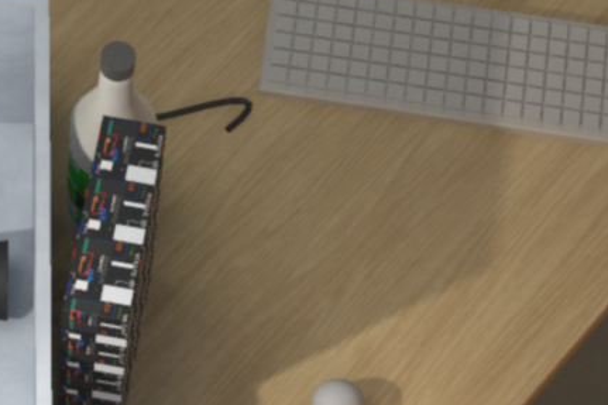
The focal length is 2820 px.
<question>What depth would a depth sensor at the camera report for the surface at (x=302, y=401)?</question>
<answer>2.57 m</answer>
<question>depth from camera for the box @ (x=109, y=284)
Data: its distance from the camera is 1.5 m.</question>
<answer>1.5 m</answer>
